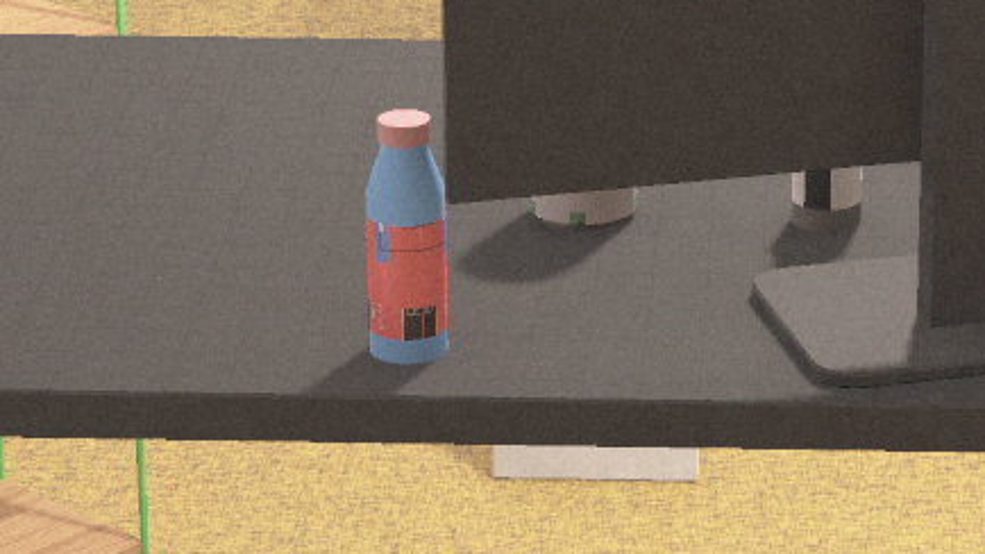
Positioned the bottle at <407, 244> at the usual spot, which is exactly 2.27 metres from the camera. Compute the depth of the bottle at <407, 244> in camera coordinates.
2.27 metres.
